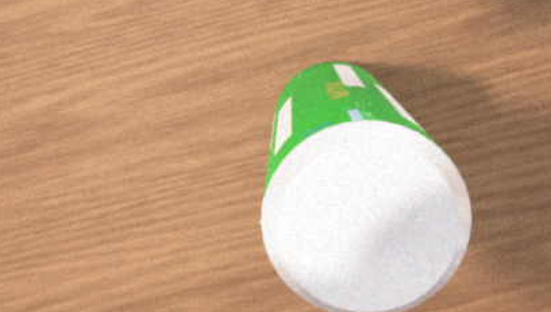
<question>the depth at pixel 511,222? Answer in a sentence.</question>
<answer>The camera sees pixel 511,222 at a depth of 0.293 m.</answer>
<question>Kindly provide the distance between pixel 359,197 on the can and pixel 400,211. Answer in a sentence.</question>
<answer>The 3D distance between pixel 359,197 on the can and pixel 400,211 comes to 0.011 m.</answer>
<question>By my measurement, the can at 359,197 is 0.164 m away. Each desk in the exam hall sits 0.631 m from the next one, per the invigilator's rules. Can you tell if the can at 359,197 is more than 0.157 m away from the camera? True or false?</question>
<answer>true</answer>
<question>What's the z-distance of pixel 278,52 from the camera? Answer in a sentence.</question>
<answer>Pixel 278,52 sits 0.299 m from the camera.</answer>
